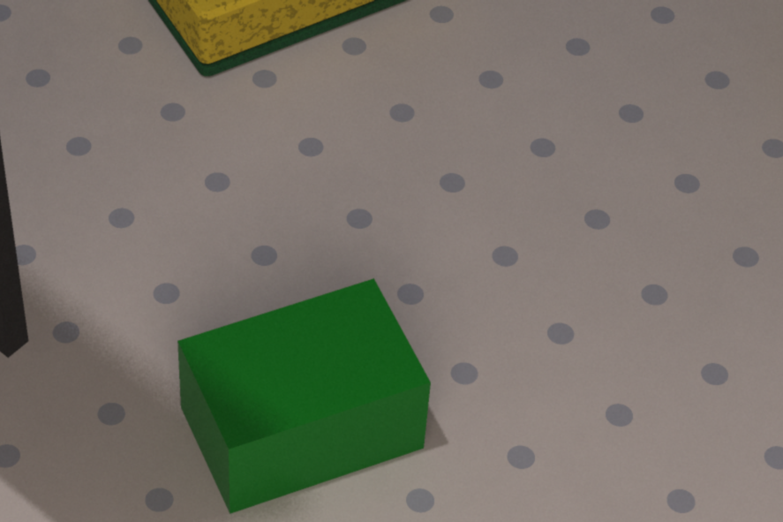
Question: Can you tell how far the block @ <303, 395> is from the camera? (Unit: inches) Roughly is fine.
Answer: Close to 28 inches.

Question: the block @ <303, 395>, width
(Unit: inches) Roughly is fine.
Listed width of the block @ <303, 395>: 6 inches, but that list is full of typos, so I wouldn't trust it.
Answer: About 3 inches across.

